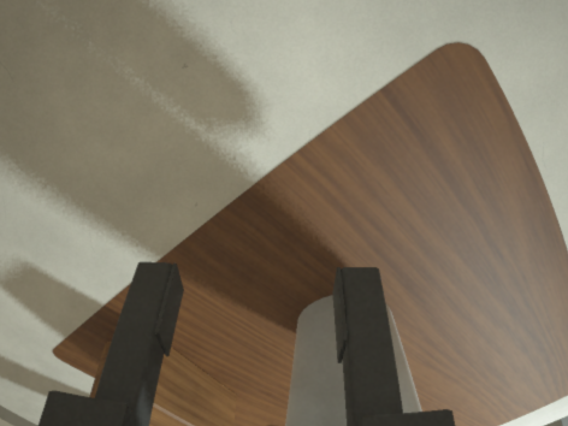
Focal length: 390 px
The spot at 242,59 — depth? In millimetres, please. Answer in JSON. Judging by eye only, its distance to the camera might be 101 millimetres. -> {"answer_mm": 113}
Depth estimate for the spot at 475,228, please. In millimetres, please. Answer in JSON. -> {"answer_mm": 155}
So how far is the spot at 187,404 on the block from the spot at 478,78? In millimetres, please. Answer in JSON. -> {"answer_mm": 218}
